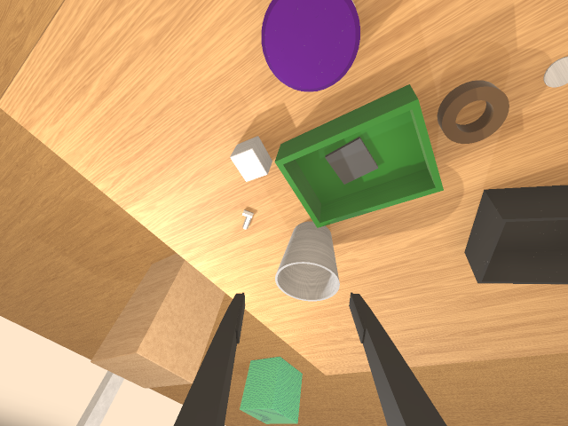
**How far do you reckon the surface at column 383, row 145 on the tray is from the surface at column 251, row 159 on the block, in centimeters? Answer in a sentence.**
The Euclidean distance from the surface at column 383, row 145 on the tray to the surface at column 251, row 159 on the block measures 15.3 cm.

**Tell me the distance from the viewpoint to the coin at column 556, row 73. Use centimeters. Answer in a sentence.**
The distance between the lens and the coin at column 556, row 73 is 25.8 cm.

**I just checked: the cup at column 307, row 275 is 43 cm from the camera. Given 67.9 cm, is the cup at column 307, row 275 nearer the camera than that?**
yes

